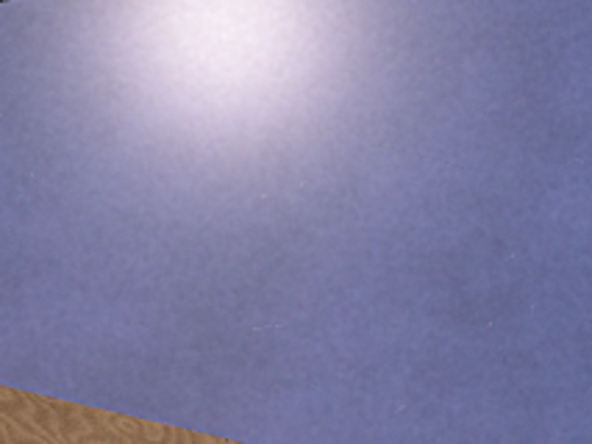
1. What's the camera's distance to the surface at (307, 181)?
42 cm
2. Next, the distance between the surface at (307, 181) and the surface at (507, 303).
9.5 cm
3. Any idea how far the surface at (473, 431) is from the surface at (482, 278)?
7 cm
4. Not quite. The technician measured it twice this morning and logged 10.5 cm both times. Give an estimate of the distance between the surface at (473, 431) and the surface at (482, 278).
10.5 cm
